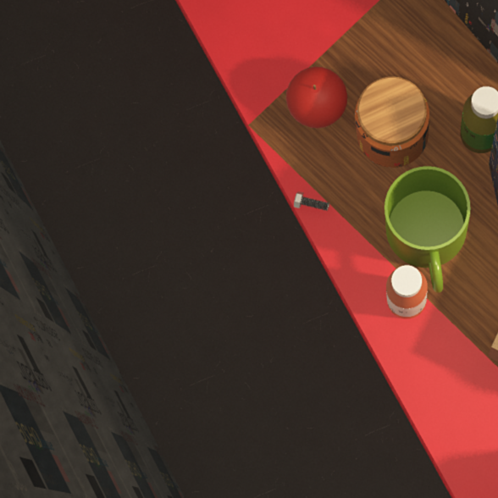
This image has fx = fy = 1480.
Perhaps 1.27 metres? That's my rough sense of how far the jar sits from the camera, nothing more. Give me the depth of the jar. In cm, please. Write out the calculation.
Actual span ≈ 7.5 cm
Opposite edges: (356, 121), (428, 121)
Span in pixels = 428 - 356 = 72 px
Distance = focal length * actual span / span in pixels = 1480 * 7.5 / 72 = 154.2 cm
